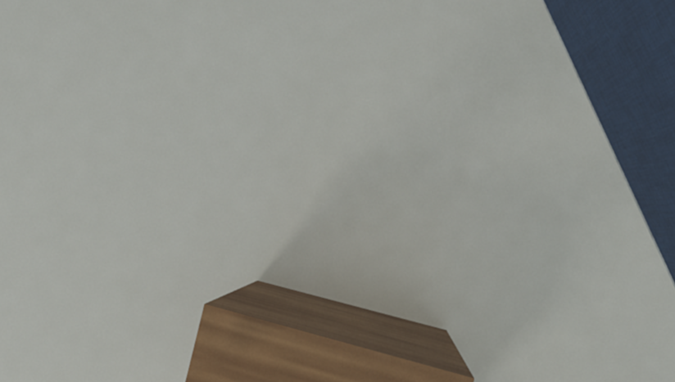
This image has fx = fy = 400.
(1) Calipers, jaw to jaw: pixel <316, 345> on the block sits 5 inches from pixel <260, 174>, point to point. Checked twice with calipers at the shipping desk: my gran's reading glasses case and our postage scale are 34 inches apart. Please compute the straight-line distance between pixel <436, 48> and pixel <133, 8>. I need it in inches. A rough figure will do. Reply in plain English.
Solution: I get 8 inches.
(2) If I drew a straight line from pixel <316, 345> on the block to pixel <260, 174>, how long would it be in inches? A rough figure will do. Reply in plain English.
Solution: 5 inches
